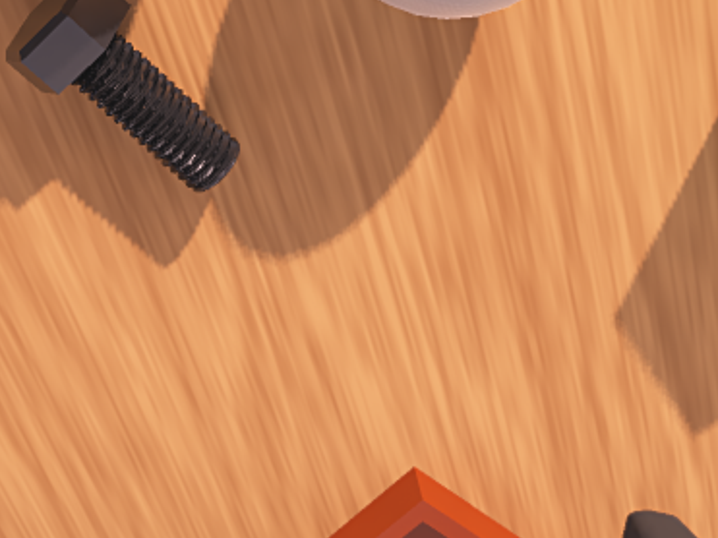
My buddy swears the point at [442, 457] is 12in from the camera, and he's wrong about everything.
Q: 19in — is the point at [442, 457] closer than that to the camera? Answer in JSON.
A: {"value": true}
